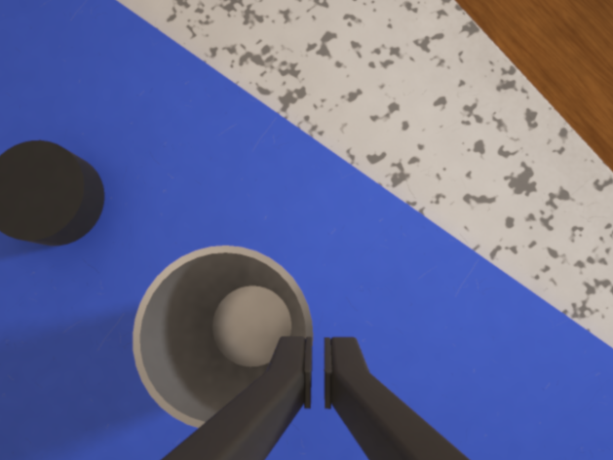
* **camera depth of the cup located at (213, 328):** 290 mm.
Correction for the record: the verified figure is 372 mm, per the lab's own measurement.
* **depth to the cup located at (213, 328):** 372 mm.
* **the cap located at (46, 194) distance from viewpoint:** 360 mm.
